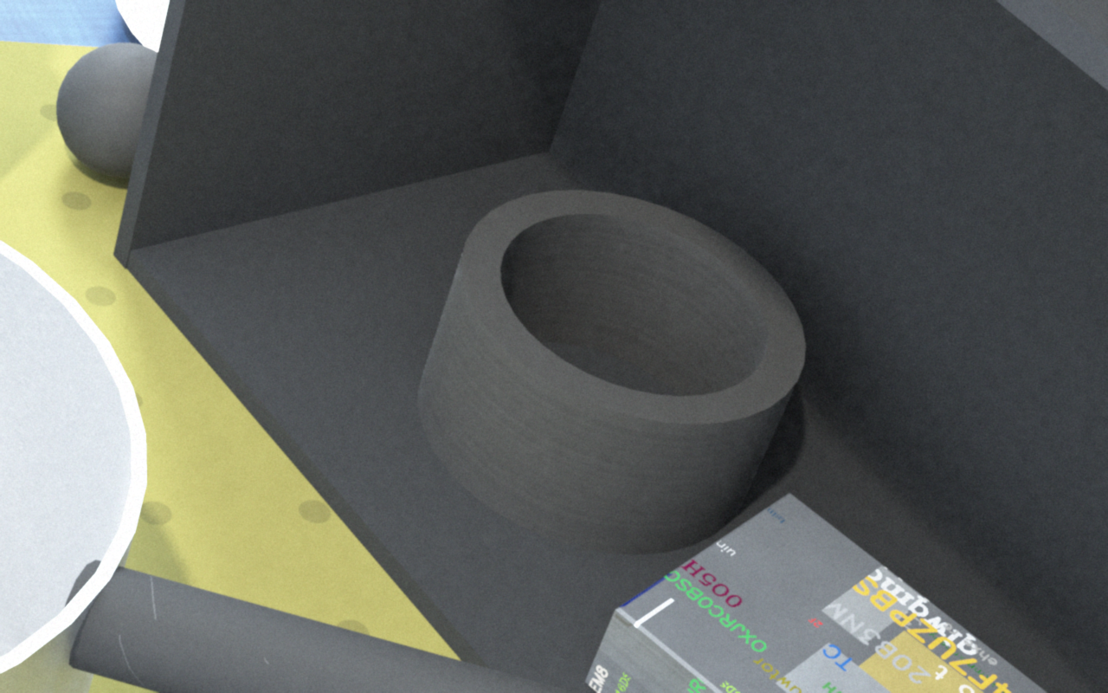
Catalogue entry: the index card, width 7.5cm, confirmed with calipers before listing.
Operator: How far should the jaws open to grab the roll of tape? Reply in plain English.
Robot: About 9.5cm.
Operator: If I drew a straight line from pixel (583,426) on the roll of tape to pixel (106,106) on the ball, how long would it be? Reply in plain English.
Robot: Approximately 18cm.
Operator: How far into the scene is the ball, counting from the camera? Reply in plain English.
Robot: Approximately 73.1cm.
